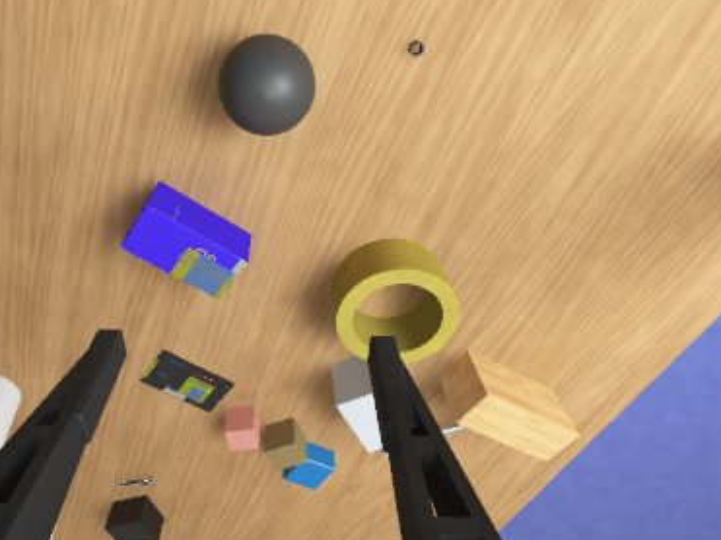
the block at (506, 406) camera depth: 495 mm.
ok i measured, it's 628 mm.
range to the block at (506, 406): 628 mm.
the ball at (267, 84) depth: 363 mm.
